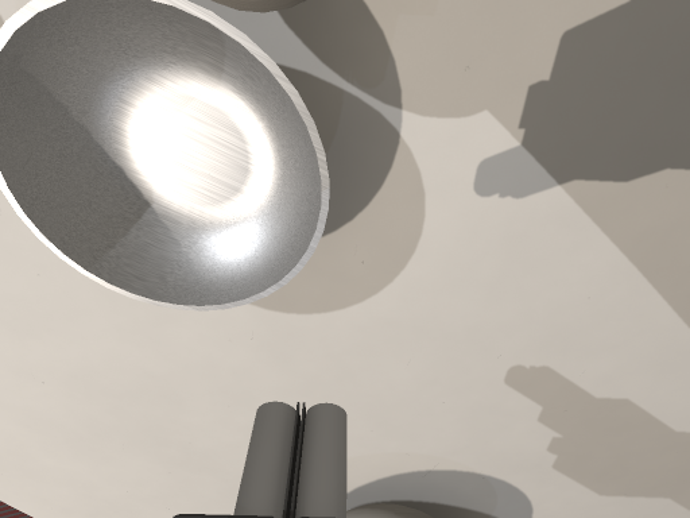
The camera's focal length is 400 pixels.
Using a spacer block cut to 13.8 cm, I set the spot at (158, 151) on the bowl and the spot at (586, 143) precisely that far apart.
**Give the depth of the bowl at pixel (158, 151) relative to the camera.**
That's 13 cm.

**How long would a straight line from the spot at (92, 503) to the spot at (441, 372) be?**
26.8 cm

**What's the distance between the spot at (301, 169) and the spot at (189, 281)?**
Straight line: 5.8 cm.

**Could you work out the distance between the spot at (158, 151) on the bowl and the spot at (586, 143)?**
13.8 cm, as you mentioned.

